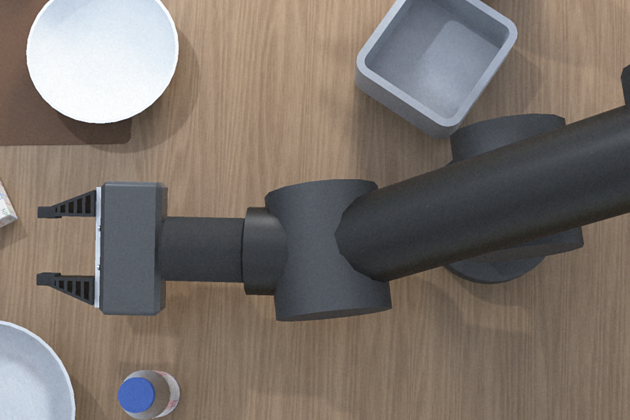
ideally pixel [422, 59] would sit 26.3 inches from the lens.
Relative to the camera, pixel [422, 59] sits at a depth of 40.5 inches.
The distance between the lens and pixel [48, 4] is 39.6 inches.
